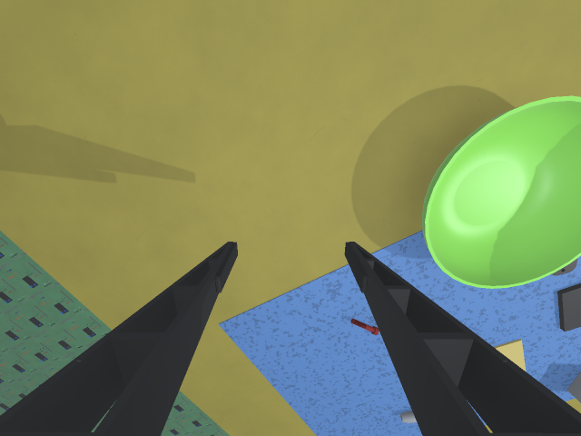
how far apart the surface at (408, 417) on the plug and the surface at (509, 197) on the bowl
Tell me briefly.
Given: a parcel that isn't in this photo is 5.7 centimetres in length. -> I'd say 33.8 centimetres.
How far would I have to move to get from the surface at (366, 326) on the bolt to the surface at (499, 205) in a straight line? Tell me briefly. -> Close to 19.1 centimetres.
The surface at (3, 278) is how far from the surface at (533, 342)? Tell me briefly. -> Roughly 173 centimetres in a straight line.
